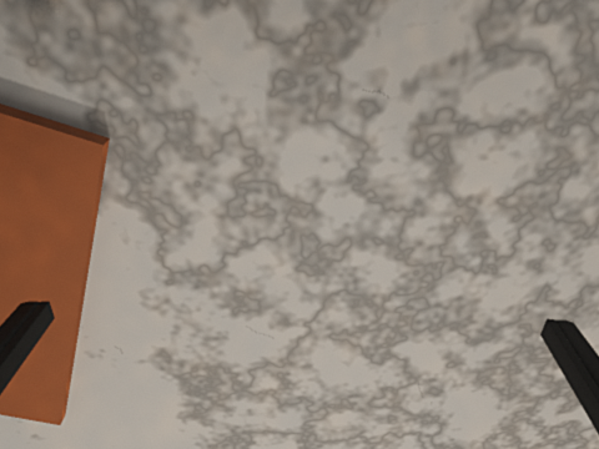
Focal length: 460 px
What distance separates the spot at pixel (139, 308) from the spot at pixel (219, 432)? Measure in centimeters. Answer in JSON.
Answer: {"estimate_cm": 6}
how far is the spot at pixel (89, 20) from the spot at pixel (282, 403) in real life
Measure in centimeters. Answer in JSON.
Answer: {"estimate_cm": 13}
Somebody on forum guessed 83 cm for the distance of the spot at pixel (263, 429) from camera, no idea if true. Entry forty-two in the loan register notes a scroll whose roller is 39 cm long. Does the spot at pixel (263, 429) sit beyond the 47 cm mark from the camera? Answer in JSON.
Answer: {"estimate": false}
